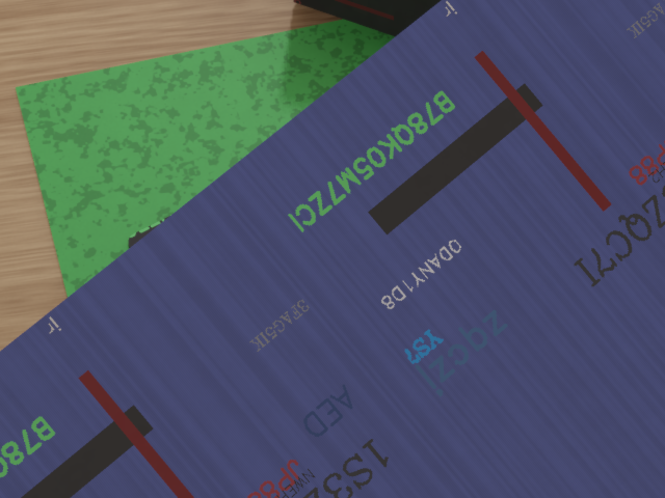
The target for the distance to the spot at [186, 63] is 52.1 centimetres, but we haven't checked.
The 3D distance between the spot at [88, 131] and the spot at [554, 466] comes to 25.4 centimetres.
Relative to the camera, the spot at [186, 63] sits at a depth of 61.8 centimetres.
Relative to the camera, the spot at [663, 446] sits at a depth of 38.9 centimetres.
